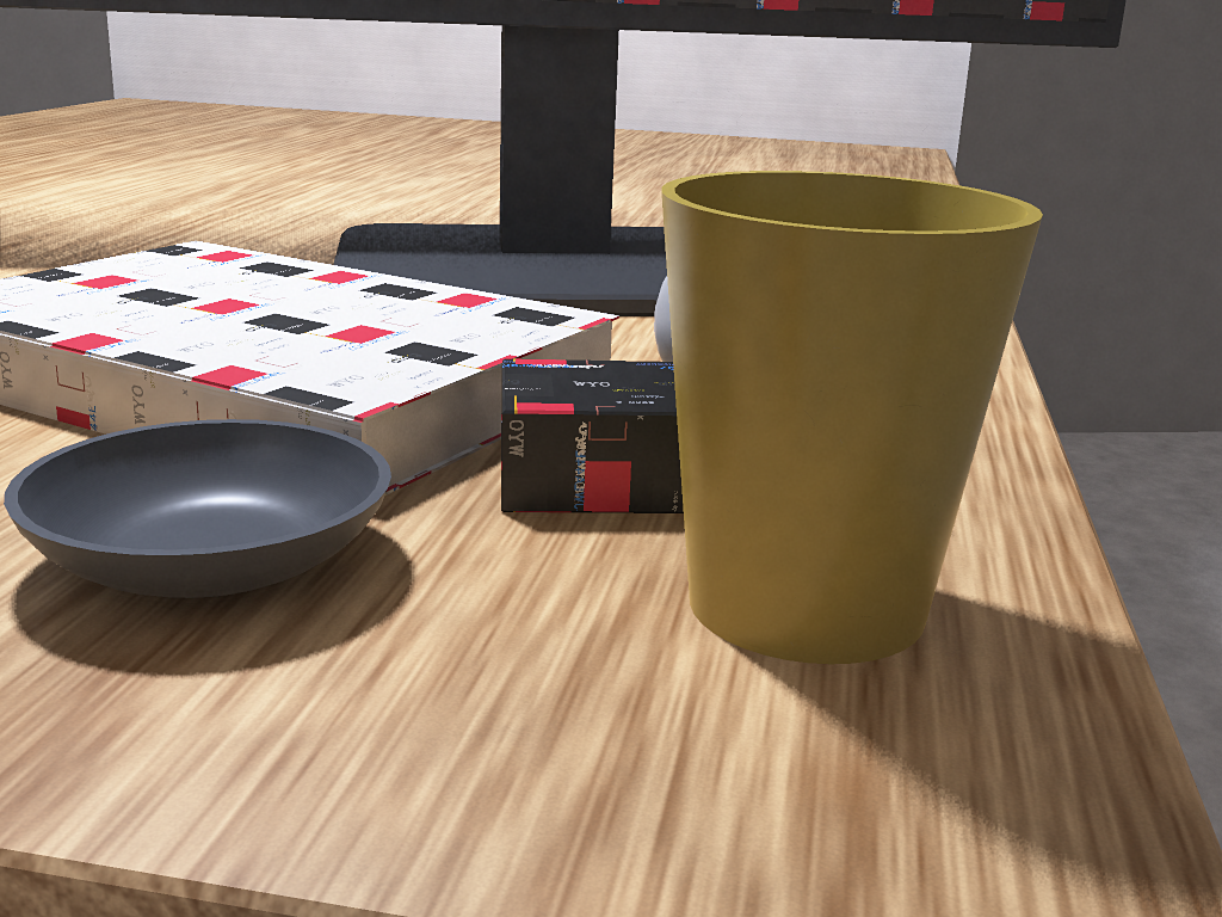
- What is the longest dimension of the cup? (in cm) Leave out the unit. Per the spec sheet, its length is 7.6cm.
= 7.6
